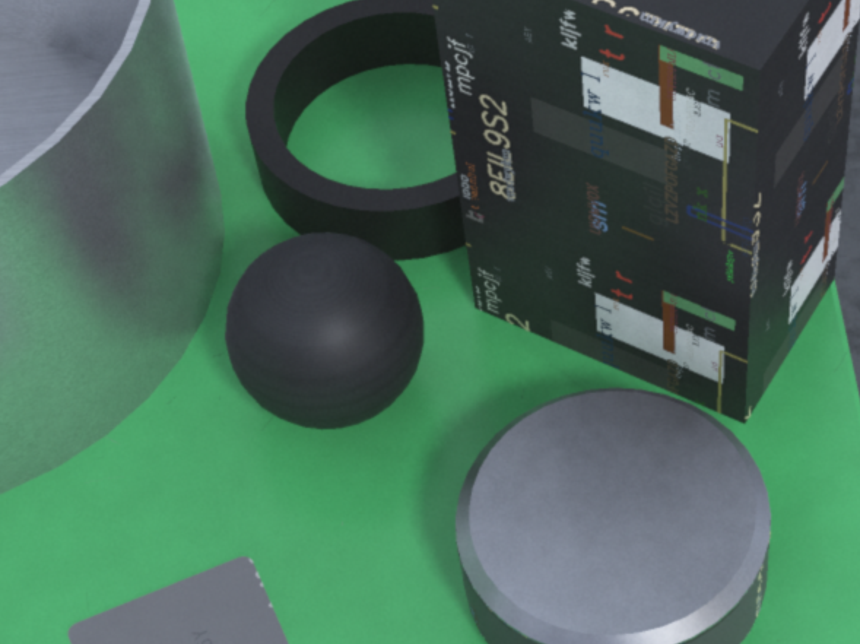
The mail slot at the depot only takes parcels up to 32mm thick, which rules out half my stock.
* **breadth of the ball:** 55mm
